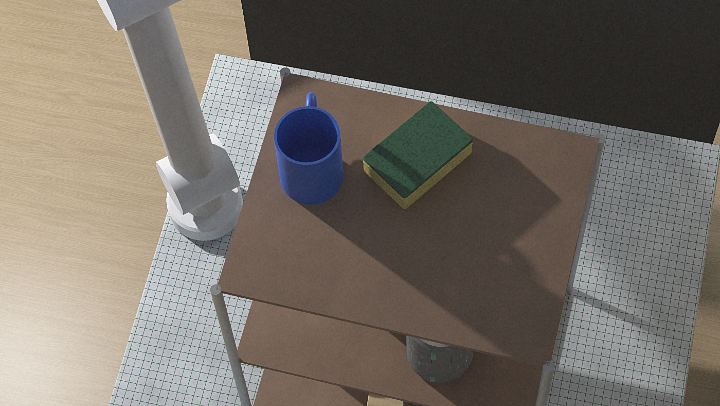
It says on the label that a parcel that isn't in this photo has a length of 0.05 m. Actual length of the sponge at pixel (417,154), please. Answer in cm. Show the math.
Distance ≈ 189.8 cm
Edges: (380, 186), (455, 122)
Apparent span = √((455 − 380)² + (186 − 122)²) = 99 px
Focal length ≈ 1680 px
True span = distance × apparent span ÷ focal length = 189.8 × 99 ÷ 1680 = 11.2 cm
